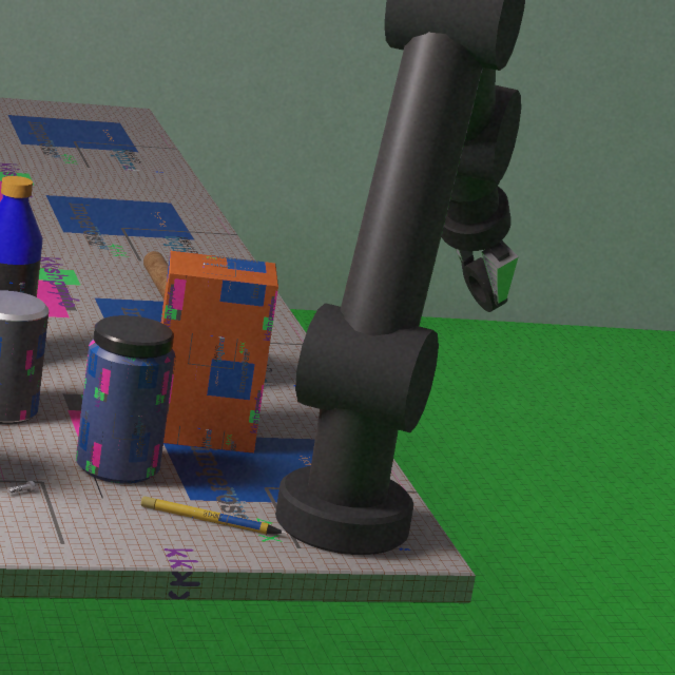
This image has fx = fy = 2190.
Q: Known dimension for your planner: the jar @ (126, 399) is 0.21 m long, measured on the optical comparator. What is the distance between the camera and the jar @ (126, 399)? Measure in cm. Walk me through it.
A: Actual size ≈ 21.0 cm (given)
Edges: (115, 482), (136, 317)
Size in the image = √((136 − 115)² + (482 − 317)²) = 166 px
Distance = focal length × actual size / size in the image = 2190 × 21.0 / 166 = 277.0 cm
